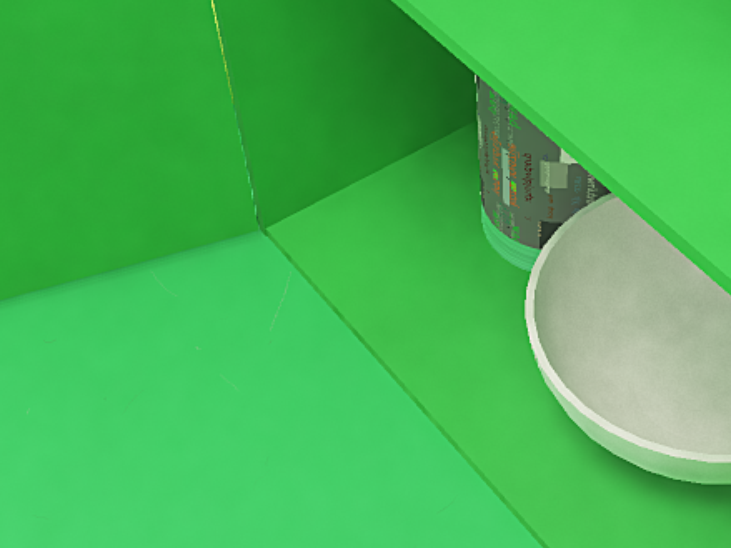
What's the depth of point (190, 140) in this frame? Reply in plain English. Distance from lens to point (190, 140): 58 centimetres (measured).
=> Seen from the camera, point (190, 140) lies at a depth of 58 centimetres.
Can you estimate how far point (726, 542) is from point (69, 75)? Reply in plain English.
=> Point (69, 75) and point (726, 542) are 29.2 centimetres apart.
